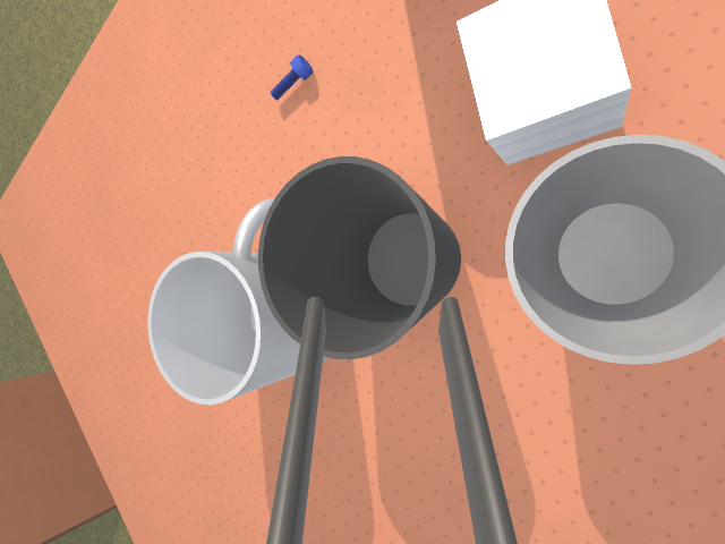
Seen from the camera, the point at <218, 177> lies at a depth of 35.6 cm.
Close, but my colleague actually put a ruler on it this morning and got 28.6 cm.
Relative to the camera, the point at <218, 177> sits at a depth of 28.6 cm.
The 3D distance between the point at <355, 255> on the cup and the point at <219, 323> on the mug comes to 8.6 cm.
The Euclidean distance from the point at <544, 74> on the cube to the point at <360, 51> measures 11.6 cm.
